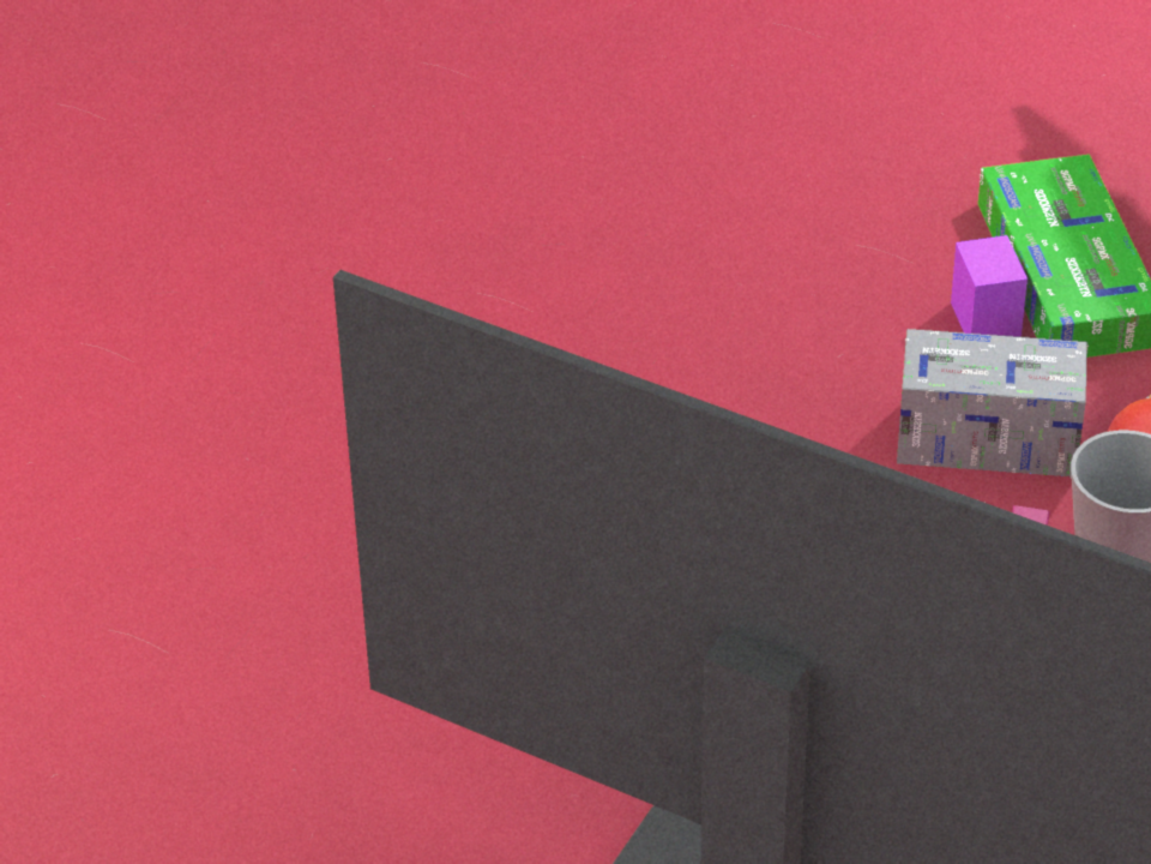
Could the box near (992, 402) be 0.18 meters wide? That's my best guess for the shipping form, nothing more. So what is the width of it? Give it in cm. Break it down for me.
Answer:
Distance ≈ 225.1 cm
Edges: (902, 396), (1084, 409)
Apparent size = √((1084 − 902)² + (409 − 396)²) = 182 px
Focal length ≈ 3140 px
Real size = distance × apparent size / focal length = 225.1 × 182 / 3140 = 13.0 cm
